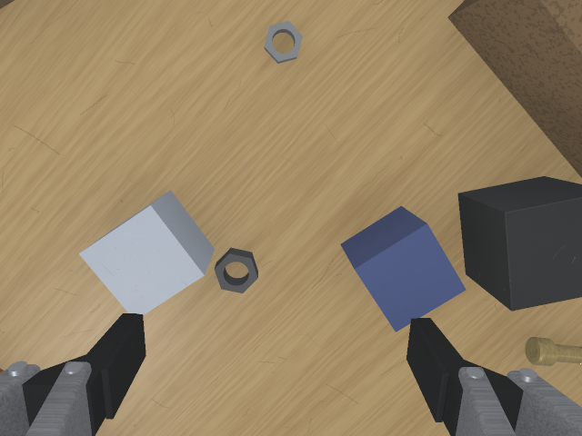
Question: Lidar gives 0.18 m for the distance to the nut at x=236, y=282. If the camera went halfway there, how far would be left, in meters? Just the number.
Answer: 0.09

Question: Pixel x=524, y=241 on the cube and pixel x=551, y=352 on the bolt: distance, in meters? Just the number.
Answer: 0.07

